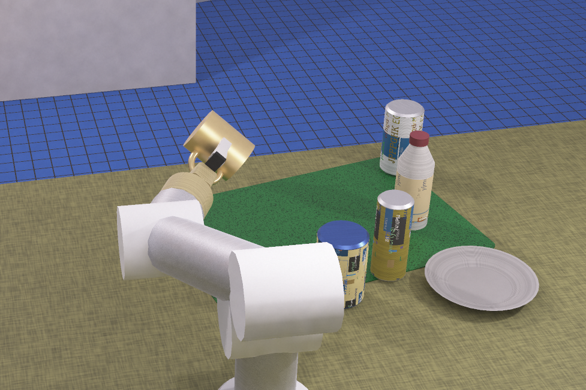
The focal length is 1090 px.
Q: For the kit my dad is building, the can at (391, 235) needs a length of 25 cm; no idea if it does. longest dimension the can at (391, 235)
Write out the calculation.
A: Distance ≈ 159.9 cm
Edge pixels: (387, 281), (397, 189)
Apparent size = √((397 − 387)² + (281 − 189)²) = 93 px
Physical size = distance × apparent size / focal length = 159.9 × 93 / 1090 = 13.6 cm
